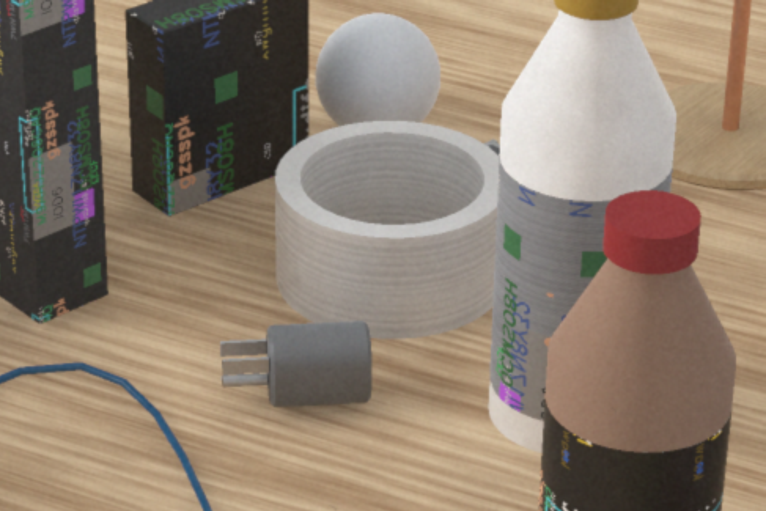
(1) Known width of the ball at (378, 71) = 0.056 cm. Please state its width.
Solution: About 0.056 m, going by the photo. Is 0.056 cm a typo?
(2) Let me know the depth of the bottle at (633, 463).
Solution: 0.9 m
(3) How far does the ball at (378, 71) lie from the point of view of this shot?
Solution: 1.241 m
